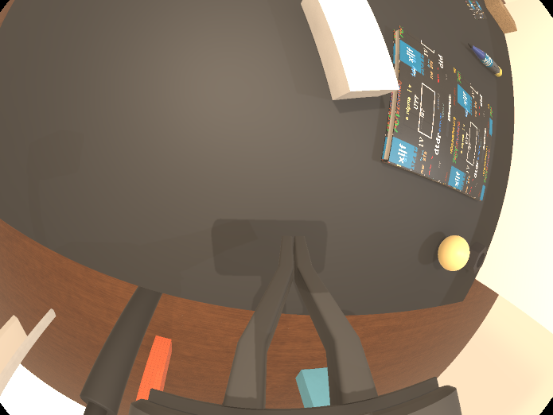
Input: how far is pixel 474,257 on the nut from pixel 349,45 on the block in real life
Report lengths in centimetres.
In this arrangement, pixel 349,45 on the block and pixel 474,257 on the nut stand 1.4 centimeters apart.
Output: About 30 centimeters, going by the photo. Is 1.4 centimeters a typo?
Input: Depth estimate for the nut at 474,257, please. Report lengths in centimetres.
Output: approximately 20 centimeters
